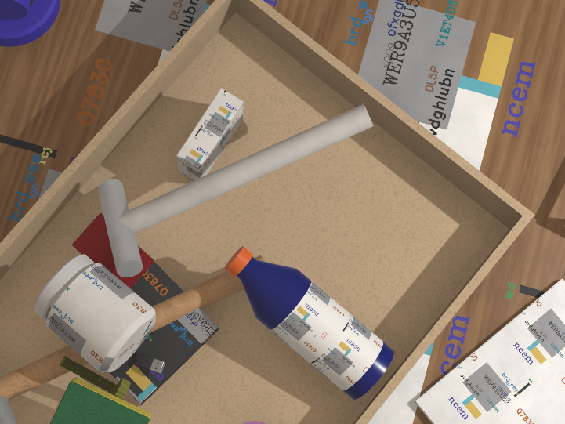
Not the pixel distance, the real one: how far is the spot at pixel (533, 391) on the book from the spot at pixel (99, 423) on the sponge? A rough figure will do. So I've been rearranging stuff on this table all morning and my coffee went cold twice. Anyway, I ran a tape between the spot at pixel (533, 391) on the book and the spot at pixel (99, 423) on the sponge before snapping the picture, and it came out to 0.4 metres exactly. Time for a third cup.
0.4 metres
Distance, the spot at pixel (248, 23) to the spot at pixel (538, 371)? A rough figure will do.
Approximately 0.4 metres
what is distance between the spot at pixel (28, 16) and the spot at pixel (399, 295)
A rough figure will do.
Approximately 0.4 metres
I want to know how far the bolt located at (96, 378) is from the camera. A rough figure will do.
Approximately 1.3 metres
